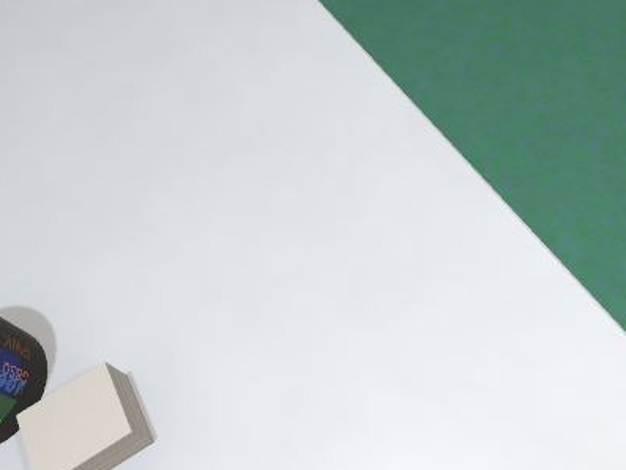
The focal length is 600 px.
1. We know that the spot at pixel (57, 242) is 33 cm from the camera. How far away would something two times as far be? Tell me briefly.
That would be 66 cm.
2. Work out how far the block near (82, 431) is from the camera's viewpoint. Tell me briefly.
Depth: 24.8 cm.
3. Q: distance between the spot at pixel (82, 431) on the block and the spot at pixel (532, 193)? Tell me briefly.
It comes to 116.3 cm.
